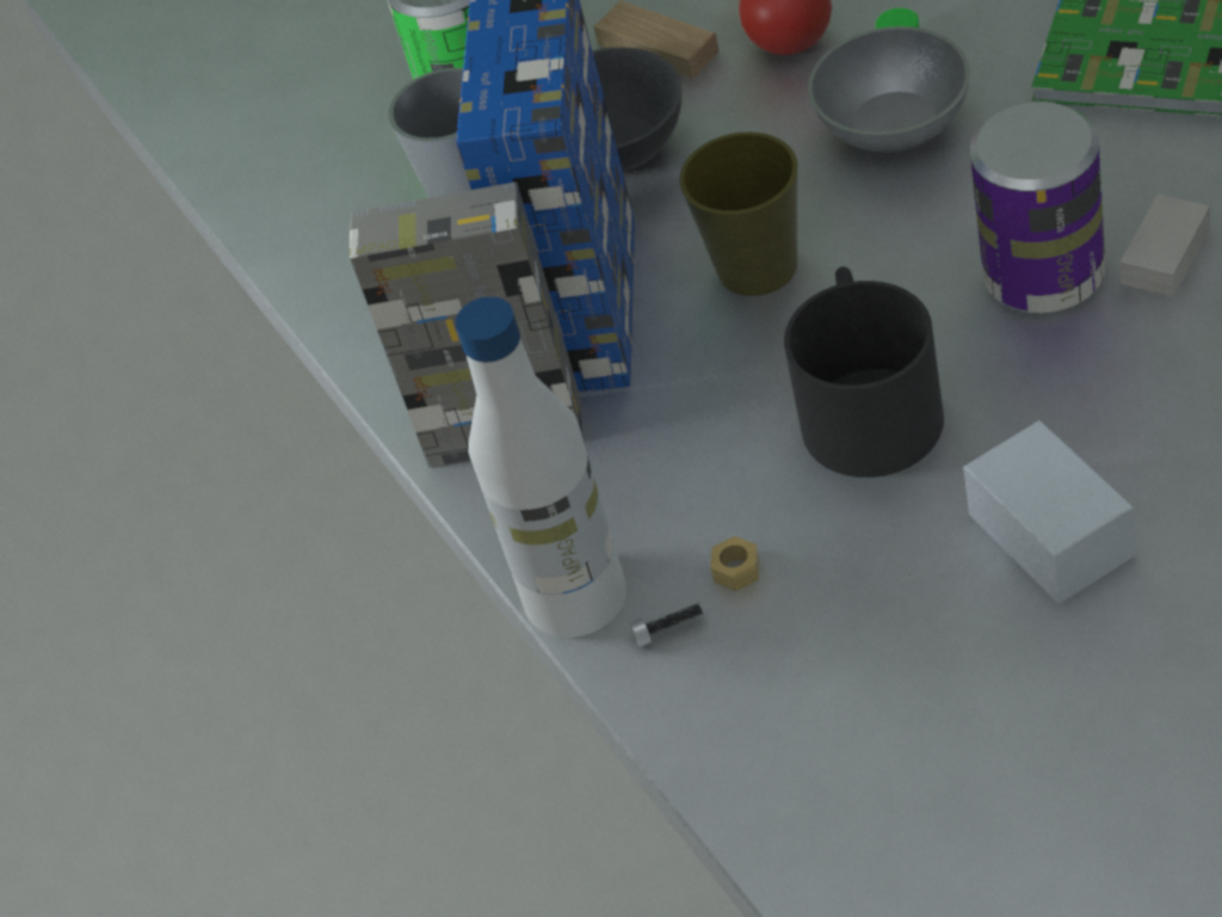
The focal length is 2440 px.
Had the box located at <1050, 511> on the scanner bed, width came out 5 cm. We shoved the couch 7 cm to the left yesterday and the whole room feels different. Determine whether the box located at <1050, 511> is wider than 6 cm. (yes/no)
No.
